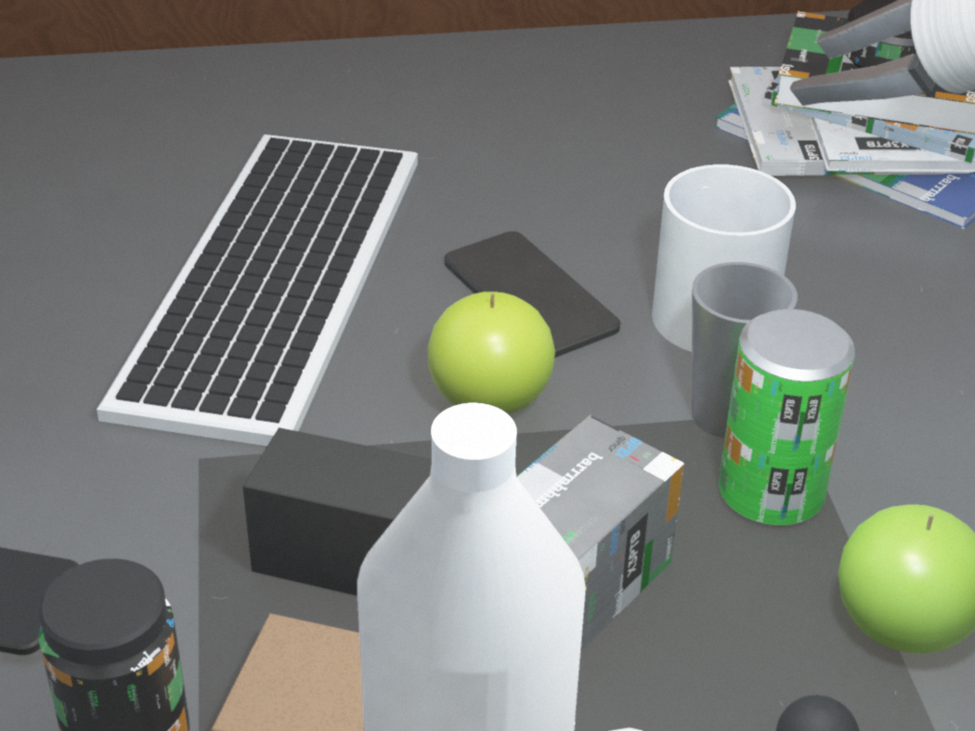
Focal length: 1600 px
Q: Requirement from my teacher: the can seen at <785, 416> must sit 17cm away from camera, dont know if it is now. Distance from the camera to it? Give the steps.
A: Actual size ~ 13.2 cm
Endpoints: (762, 523), (804, 310)
Apparent size = sqrt((804 - 762)**2 + (523 - 310)**2) = 217 px
Depth = focal length * actual size / apparent size = 1600 * 13.2 / 217 = 97.3 cm
